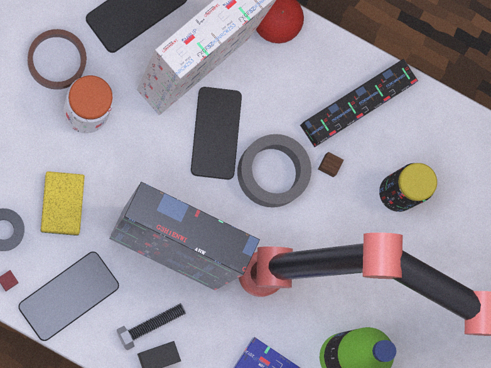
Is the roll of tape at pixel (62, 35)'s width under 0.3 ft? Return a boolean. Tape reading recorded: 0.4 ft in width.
False

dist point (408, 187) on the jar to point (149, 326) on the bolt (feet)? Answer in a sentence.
A straight line from point (408, 187) on the jar to point (149, 326) on the bolt would be 1.9 ft long.

